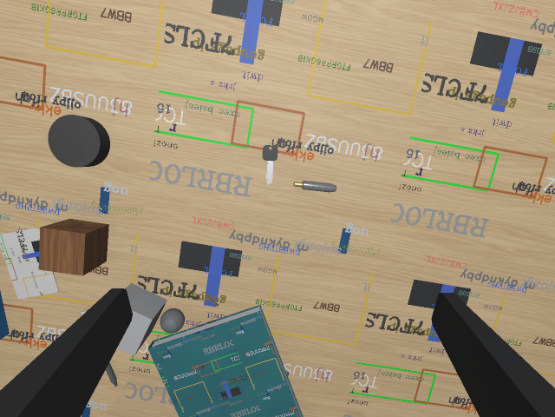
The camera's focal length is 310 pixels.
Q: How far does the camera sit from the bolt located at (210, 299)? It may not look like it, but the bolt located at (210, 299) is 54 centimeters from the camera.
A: 54 centimeters
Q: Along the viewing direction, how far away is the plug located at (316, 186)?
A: approximately 50 centimeters
